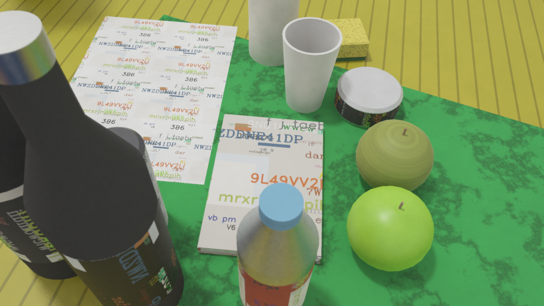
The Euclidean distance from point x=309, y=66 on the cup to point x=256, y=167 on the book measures 13.1 centimetres.
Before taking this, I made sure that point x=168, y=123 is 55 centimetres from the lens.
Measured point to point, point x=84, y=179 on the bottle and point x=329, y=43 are 37 centimetres apart.
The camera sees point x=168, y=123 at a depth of 55 centimetres.
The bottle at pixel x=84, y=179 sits 23.8 centimetres from the camera.
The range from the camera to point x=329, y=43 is 52.9 centimetres.
